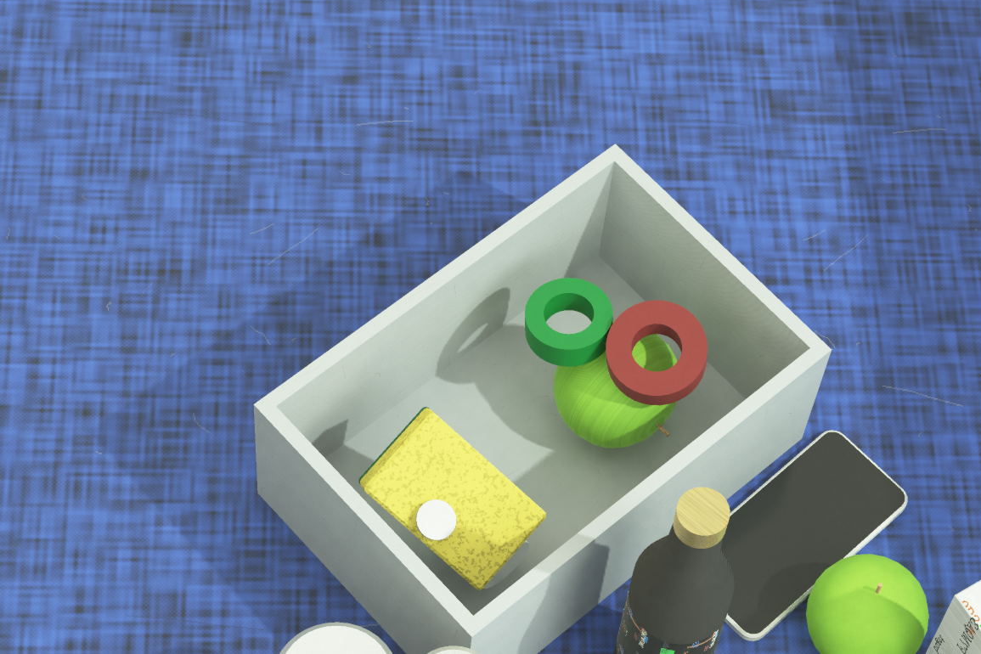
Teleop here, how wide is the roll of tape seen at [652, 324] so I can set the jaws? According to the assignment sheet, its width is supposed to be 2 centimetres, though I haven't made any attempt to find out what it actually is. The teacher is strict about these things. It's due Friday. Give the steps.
Depth ≈ 167.0 cm
Edges: (606, 352), (707, 352)
Size in pixels = 707 − 606 = 101 px
Focal length ≈ 2660 px
Actual size = depth × size in pixels ÷ focal length = 167.0 × 101 ÷ 2660 = 6.3 cm
